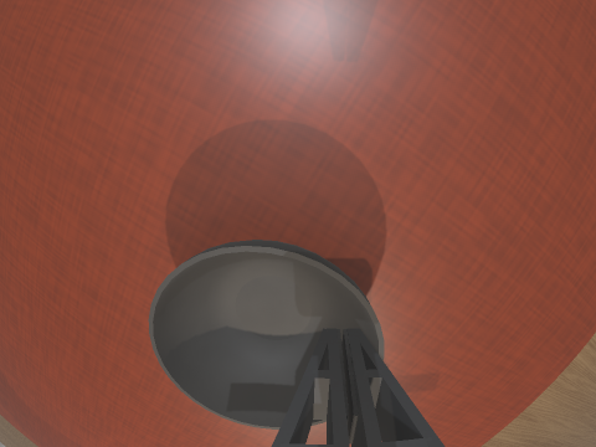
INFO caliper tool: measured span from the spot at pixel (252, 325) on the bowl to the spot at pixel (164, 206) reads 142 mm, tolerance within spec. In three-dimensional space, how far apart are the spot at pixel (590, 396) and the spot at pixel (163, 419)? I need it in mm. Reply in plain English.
Straight-line distance, the spot at pixel (590, 396) to the spot at pixel (163, 419): 2847 mm.
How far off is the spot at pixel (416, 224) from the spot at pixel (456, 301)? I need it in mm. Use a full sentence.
A string stretched from the spot at pixel (456, 301) to the spot at pixel (416, 224) would measure 97 mm.
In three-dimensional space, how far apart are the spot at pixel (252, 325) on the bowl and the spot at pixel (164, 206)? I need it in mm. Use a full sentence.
In the real scene, the spot at pixel (252, 325) on the bowl and the spot at pixel (164, 206) are separated by 142 mm, point to point.
